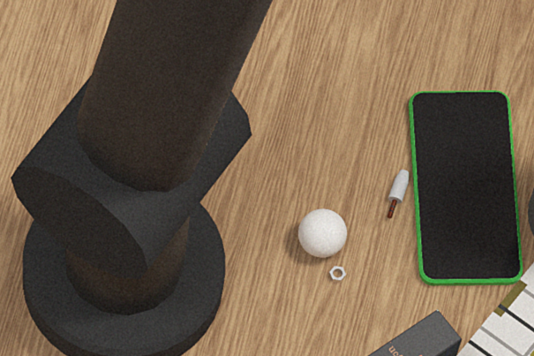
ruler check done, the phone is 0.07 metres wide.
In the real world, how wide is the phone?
From what you told me, 0.07 metres.
